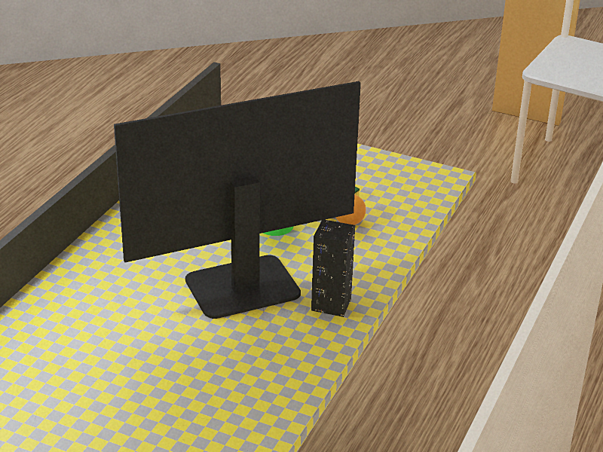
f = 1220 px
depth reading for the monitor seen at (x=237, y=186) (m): 2.5
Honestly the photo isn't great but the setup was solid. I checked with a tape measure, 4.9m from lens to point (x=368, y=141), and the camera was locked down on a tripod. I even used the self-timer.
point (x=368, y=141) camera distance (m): 4.9
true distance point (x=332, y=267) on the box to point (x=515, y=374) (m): 0.5
